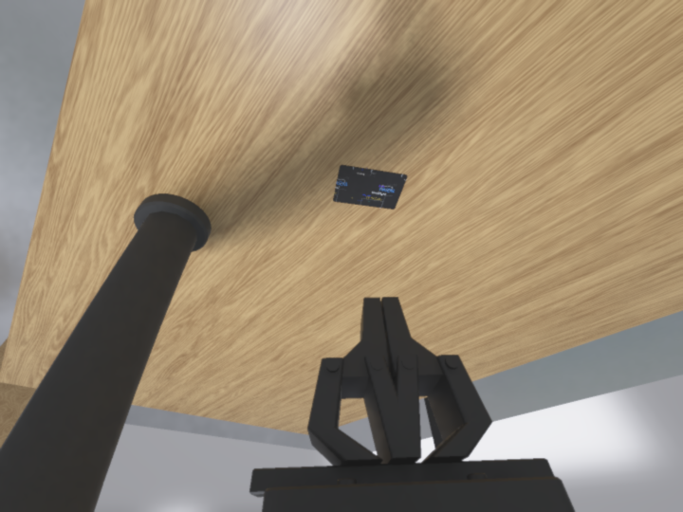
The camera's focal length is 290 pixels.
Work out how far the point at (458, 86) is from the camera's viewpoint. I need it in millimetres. The distance from the camera to the point at (458, 86) is 292 mm.
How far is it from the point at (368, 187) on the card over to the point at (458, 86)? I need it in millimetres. Measured in 3D, the distance from the point at (368, 187) on the card to the point at (458, 86) is 141 mm.
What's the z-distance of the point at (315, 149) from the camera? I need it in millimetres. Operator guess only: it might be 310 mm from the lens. Measured from the camera, the point at (315, 149) is 333 mm away.
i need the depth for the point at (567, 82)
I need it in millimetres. Along the camera's viewing axis, the point at (567, 82) is 293 mm out.
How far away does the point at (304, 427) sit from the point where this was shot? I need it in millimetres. Seen from the camera, the point at (304, 427) lies at a depth of 1173 mm.
